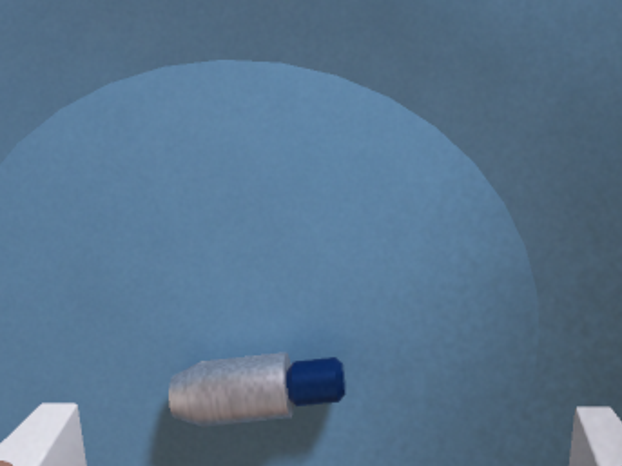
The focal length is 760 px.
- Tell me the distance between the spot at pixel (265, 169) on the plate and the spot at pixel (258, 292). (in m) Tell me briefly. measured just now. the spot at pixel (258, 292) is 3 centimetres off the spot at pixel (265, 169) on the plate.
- Straight line: 0.03 m.
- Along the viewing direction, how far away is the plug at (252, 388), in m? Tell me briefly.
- That's 0.174 m.
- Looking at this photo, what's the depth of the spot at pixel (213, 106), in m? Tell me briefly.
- That's 0.163 m.
